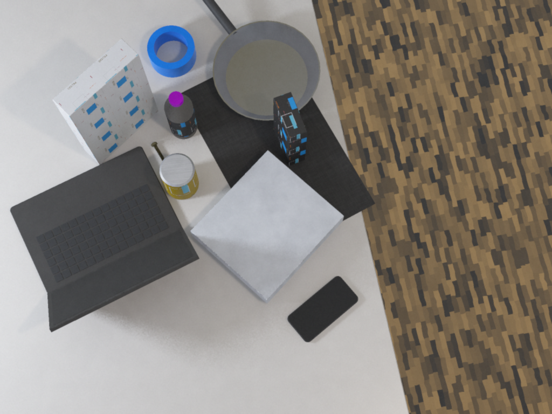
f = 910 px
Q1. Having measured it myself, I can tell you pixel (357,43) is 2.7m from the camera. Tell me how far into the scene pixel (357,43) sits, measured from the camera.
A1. 2.7m

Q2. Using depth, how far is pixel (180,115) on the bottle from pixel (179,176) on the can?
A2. 0.1m

